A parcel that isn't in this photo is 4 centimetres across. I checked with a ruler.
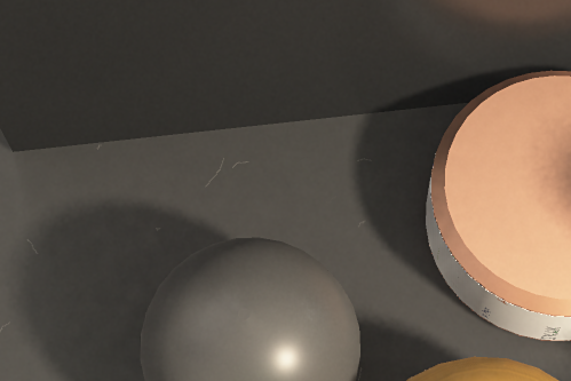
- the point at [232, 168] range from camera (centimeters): 47
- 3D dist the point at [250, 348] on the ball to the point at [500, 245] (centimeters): 9.1
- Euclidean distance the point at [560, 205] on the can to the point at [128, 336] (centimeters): 14.7
